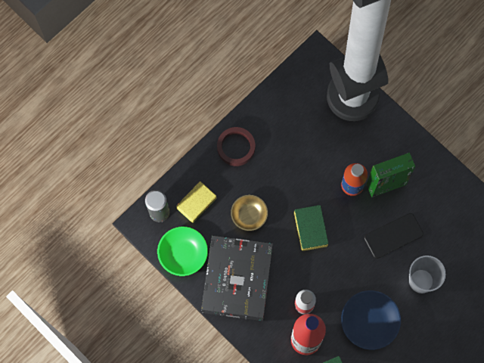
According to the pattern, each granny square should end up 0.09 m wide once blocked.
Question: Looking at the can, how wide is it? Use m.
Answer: 0.05 m.

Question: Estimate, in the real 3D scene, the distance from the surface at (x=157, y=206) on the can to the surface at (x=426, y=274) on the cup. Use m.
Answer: 0.71 m.

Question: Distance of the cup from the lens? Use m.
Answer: 3.01 m.

